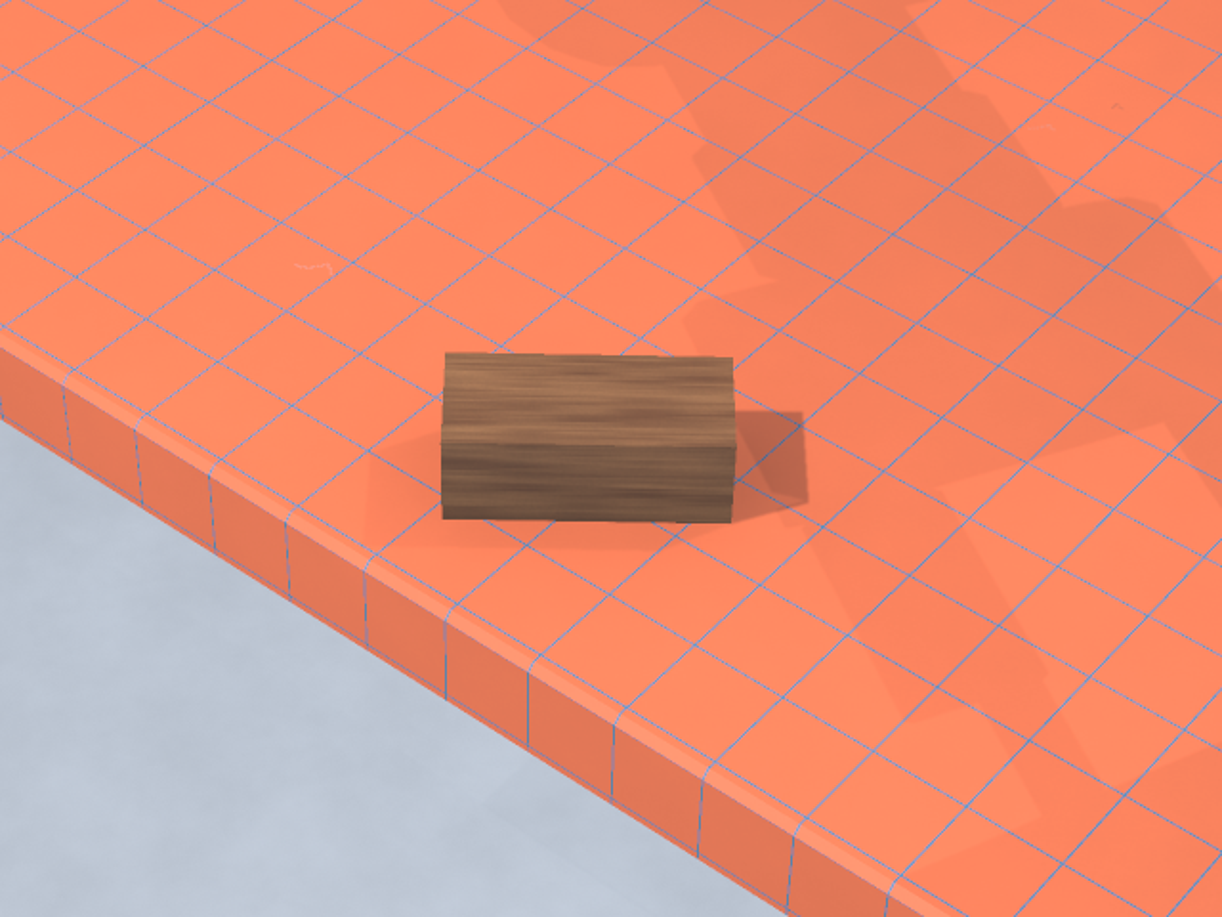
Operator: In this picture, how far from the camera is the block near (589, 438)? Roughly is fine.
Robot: roughly 72 cm
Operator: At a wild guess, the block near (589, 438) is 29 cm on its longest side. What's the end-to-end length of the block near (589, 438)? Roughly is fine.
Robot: roughly 7 cm
